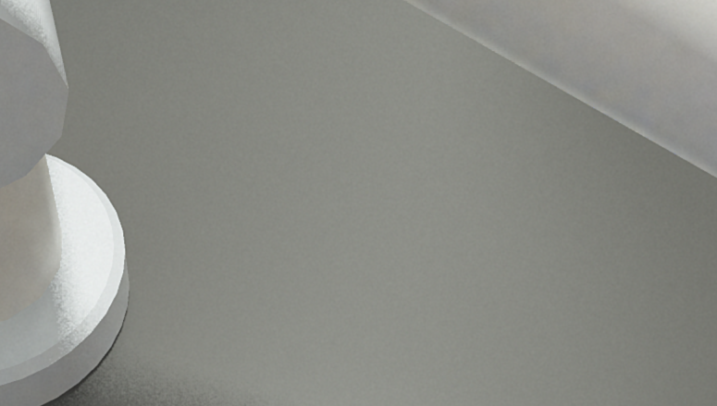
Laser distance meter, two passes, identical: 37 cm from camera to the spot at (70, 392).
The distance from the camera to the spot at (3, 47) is 23.4 cm.
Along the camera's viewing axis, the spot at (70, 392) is 37 cm out.
